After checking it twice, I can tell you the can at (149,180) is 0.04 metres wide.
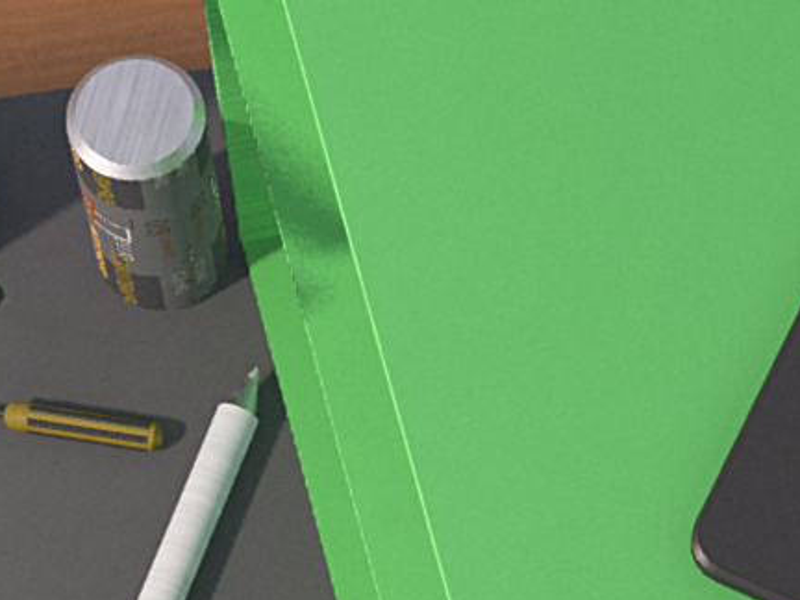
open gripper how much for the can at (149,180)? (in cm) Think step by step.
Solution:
True size = 4.0 cm (as stated)
There's nothing to calculate: the width is 4.0 cm.
